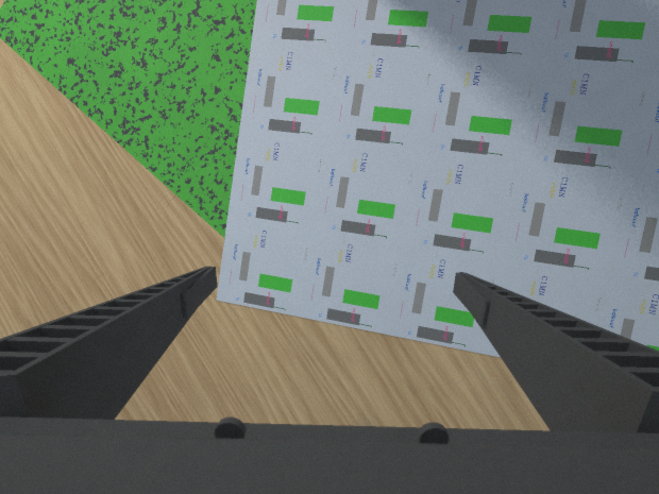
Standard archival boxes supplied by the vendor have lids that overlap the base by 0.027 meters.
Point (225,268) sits 0.207 meters from the camera.
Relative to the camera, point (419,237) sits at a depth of 0.186 meters.
